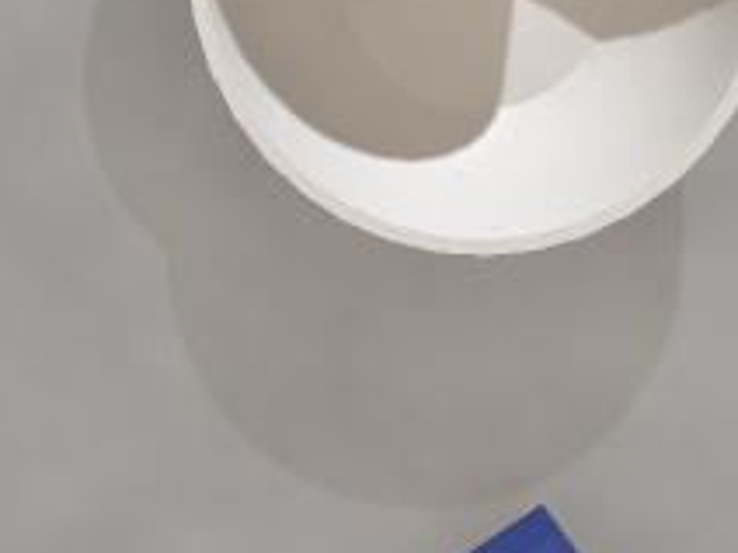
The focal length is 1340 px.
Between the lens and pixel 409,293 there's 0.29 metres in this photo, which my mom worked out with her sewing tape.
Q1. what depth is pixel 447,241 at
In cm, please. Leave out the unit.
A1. 25.3

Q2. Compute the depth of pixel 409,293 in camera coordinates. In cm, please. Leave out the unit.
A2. 29

